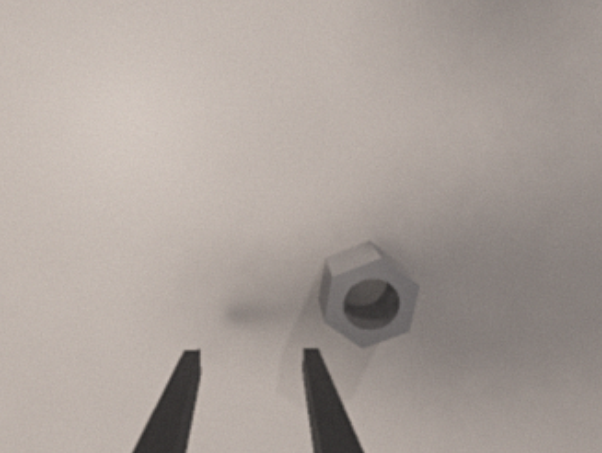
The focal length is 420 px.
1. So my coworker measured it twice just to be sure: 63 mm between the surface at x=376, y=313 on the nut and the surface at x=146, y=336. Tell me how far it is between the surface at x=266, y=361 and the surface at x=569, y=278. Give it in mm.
86 mm.
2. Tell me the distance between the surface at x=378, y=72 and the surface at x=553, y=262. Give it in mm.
70 mm.
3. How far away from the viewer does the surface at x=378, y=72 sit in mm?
100 mm.
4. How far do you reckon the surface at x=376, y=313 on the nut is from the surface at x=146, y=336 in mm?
63 mm.
